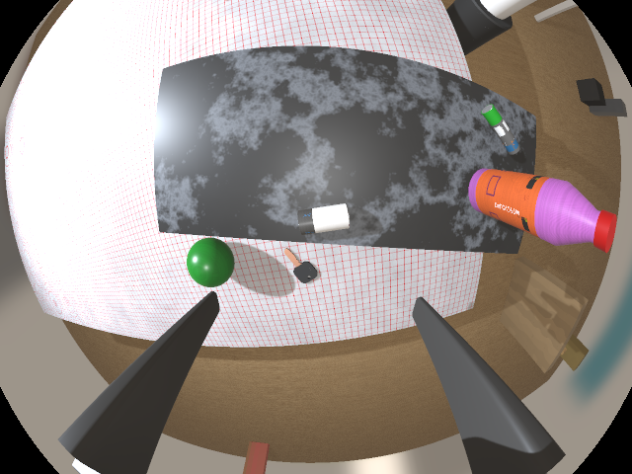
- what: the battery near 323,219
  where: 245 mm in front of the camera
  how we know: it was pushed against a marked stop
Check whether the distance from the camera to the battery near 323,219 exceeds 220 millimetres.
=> yes
